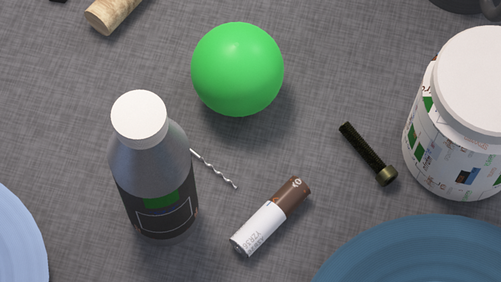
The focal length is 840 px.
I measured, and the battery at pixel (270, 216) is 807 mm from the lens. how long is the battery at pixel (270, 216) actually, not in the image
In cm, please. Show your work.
Distance ≈ 80.7 cm (as stated)
Edges: (236, 250), (304, 182)
Apparent size = √((304 − 236)² + (250 − 182)²) = 96 px
True size = distance × apparent size / focal length = 80.7 × 96 / 840 = 9.2 cm
